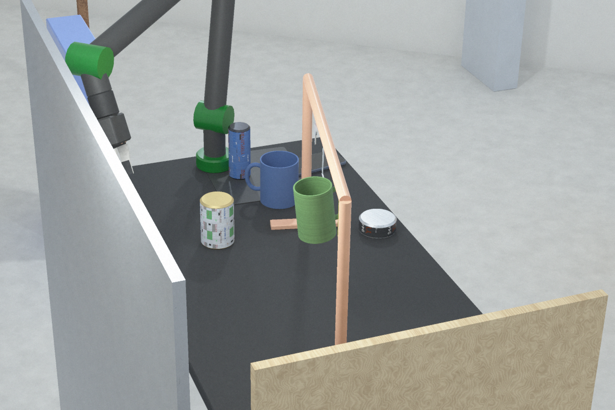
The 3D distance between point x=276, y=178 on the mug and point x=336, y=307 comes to 2 ft.
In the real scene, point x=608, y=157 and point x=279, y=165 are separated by 8 ft, point to point.
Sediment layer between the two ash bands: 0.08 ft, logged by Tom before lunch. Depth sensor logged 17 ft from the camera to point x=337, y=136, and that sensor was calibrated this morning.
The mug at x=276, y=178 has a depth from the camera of 9 ft.
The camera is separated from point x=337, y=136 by 17 ft.
